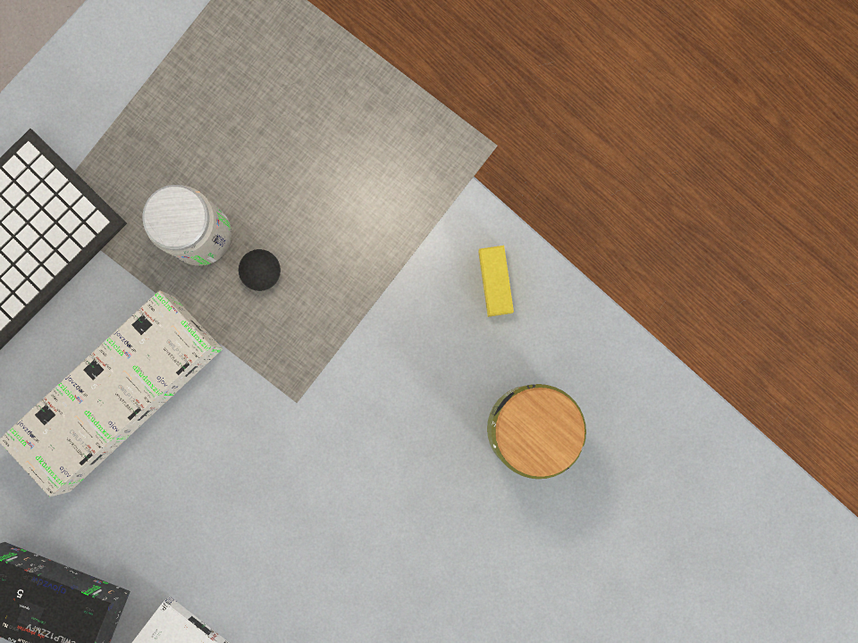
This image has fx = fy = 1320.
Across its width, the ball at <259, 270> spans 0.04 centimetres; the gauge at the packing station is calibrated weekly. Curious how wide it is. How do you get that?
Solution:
0.04 centimetres can't be right, so I'll go by the picture.
Distance ≈ 124.5 cm
Opposite edges: (239, 270), (280, 270)
Size in the image = 280 − 239 = 41 px
Physical size = distance × size in the image / focal length = 124.5 × 41 / 1320 = 3.9 cm
